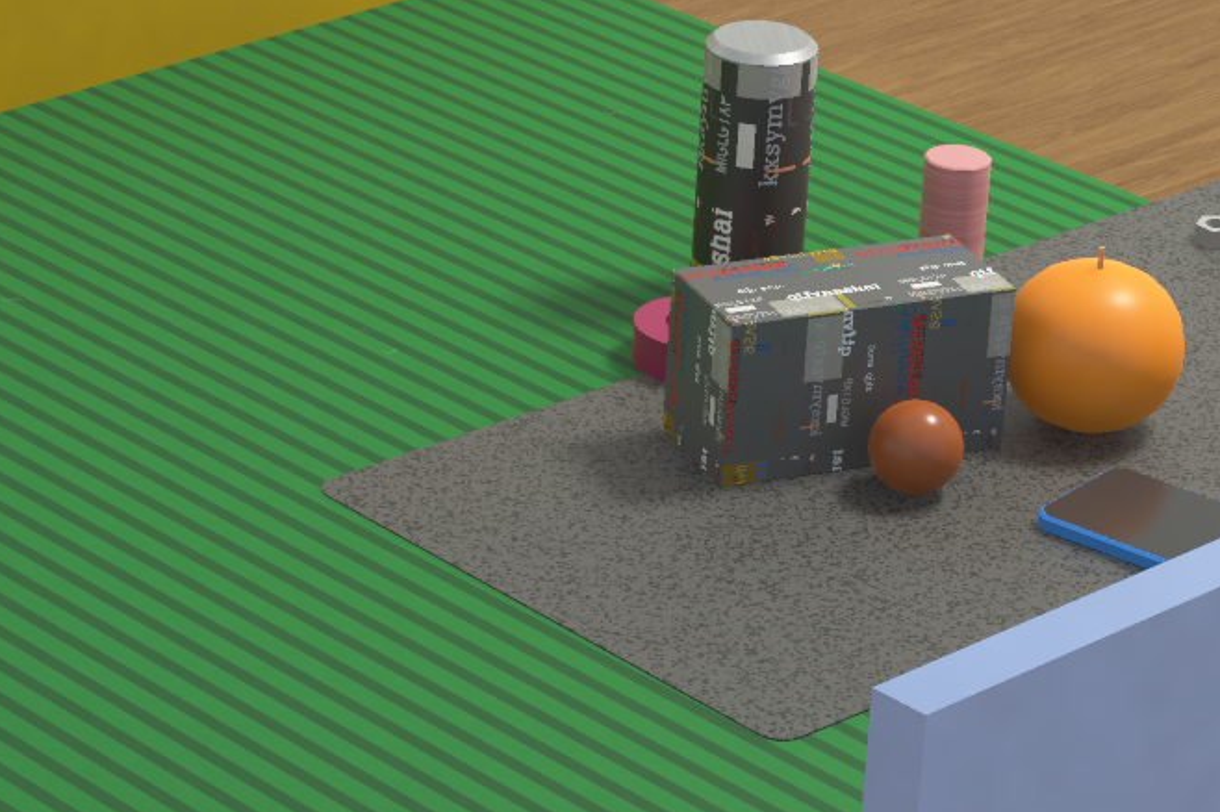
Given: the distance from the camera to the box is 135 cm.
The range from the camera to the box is 135 cm.
